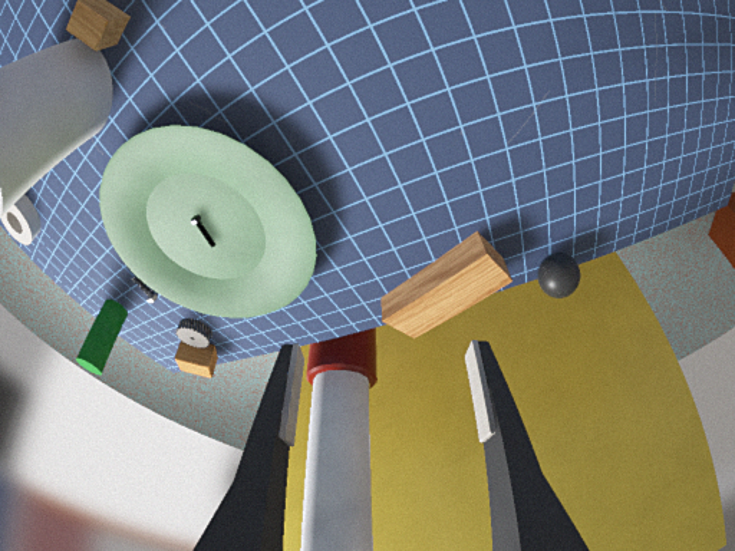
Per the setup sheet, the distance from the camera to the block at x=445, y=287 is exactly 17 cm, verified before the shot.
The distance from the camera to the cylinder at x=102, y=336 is 19 cm.
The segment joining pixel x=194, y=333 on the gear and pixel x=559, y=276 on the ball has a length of 26.7 cm.
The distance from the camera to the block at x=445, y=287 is 17 cm.
